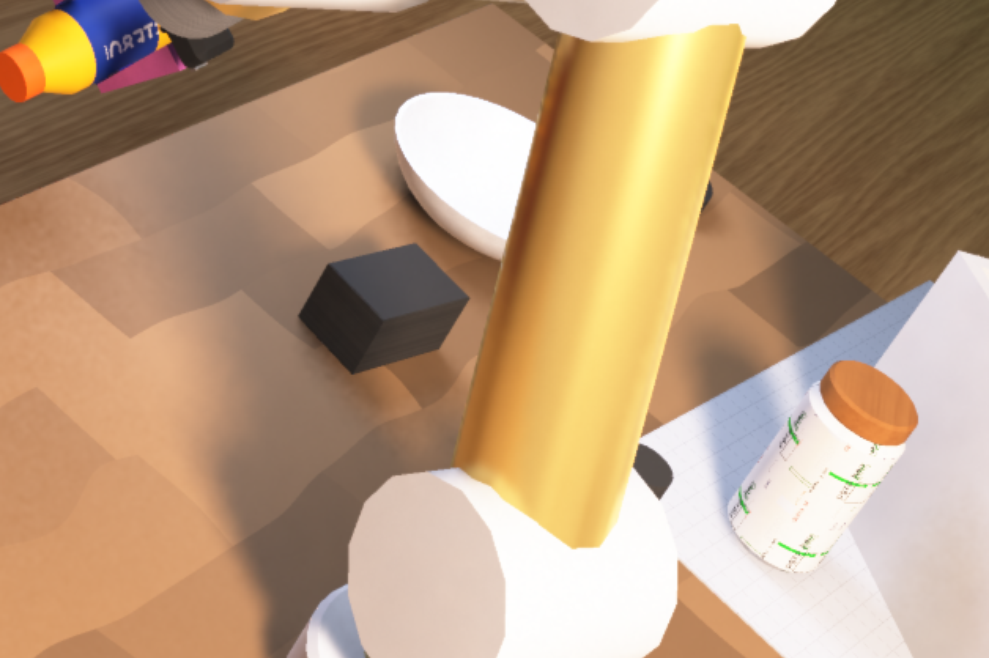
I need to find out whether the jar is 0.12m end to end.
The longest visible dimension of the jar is 0.13m.
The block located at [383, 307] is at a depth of 1.34m.
